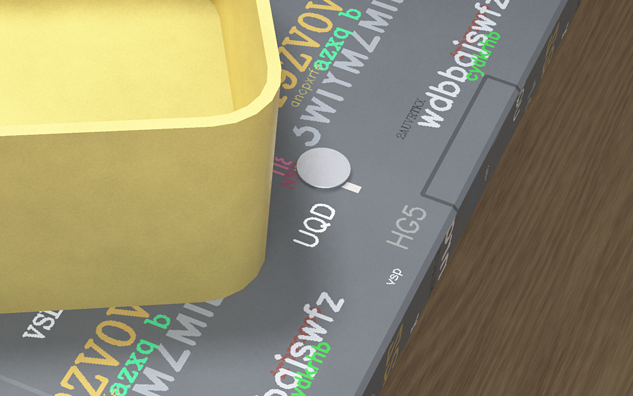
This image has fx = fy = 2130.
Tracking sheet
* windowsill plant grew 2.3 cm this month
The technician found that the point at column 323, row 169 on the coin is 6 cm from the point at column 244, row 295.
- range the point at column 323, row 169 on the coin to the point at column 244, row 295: 6 cm.
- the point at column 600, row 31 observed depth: 164 cm.
